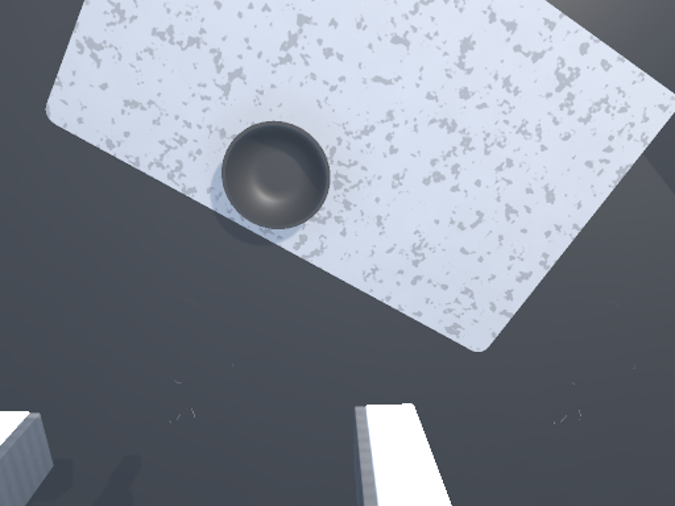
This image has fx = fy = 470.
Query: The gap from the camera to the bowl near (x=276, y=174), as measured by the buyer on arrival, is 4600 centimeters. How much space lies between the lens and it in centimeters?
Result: It looks closer to 39.4 centimeters, so I'd double-check that 4600 centimeters.
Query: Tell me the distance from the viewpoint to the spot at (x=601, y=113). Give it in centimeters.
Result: Its depth is about 38.2 centimeters.
